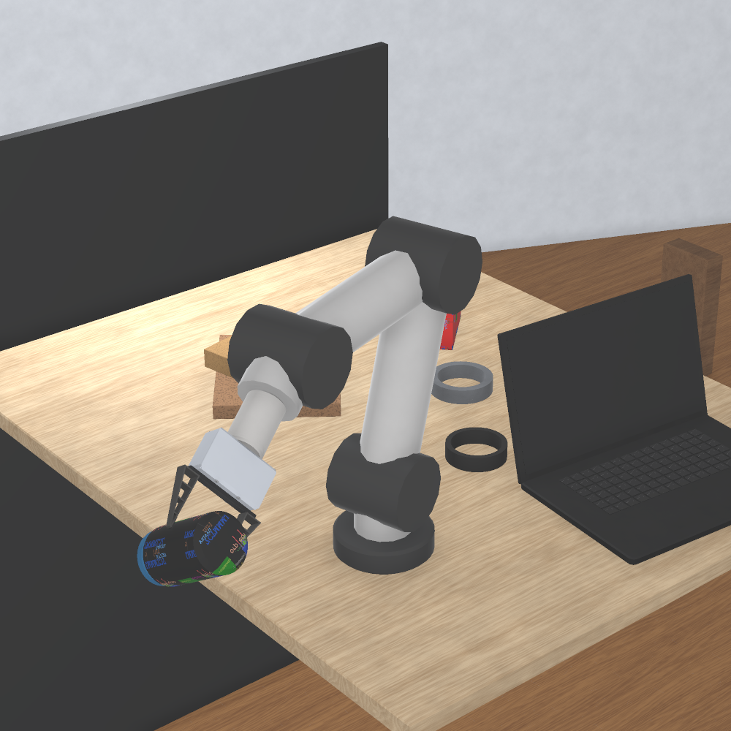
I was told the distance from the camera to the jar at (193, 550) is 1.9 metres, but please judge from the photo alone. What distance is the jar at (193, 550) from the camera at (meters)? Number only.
1.92
